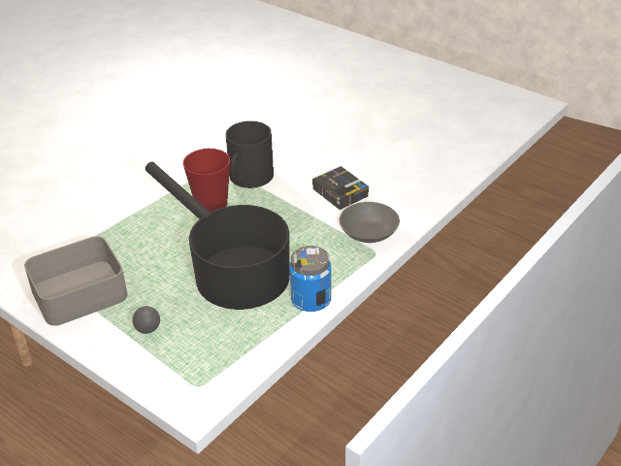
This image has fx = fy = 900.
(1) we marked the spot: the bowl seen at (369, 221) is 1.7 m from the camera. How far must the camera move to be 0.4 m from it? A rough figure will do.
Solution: 1.3 m
